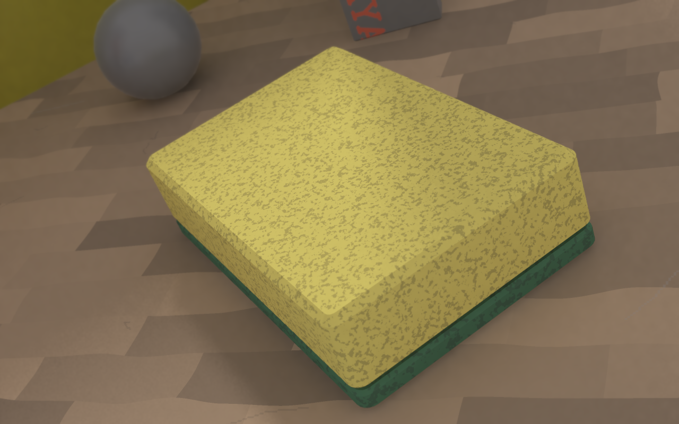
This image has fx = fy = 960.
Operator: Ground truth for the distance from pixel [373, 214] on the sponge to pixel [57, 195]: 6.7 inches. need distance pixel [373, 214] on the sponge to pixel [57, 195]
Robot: 6.7 inches
